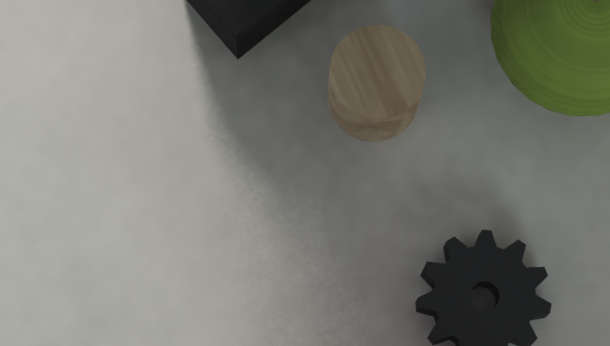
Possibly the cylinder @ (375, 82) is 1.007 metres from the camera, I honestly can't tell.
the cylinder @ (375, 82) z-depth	0.75 metres
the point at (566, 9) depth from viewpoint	0.731 metres
